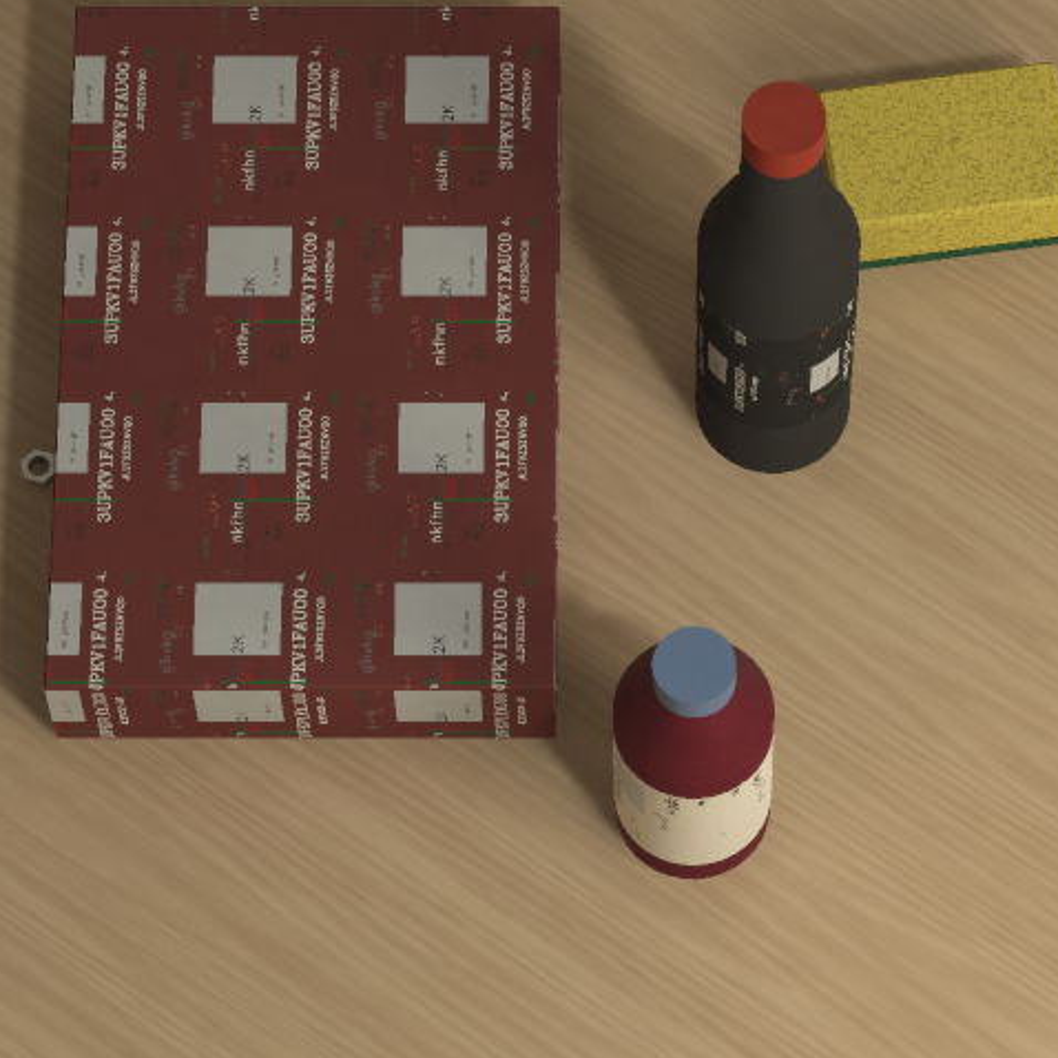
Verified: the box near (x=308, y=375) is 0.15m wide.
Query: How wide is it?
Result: 0.15m
